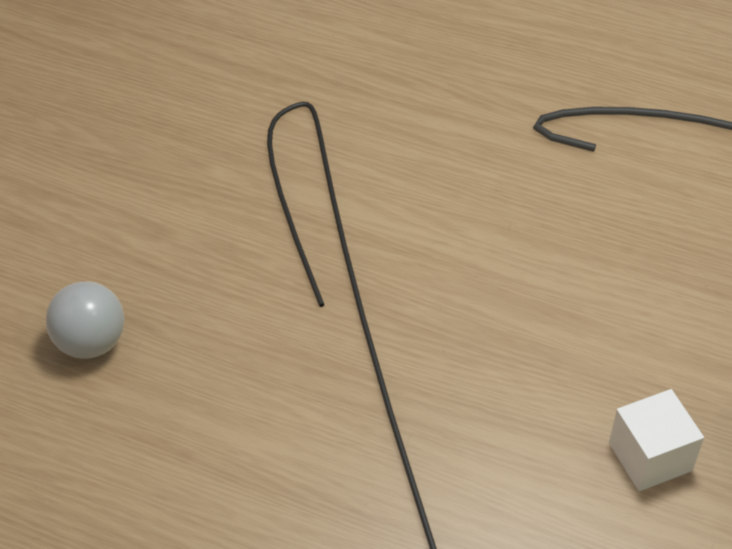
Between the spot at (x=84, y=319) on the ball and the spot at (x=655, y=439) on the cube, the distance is 30.4 centimeters.
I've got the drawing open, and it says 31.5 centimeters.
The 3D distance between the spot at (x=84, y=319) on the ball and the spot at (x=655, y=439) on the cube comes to 31.5 centimeters.
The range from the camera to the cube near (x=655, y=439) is 69.5 centimeters.
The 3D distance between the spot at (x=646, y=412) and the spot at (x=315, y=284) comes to 21.3 centimeters.
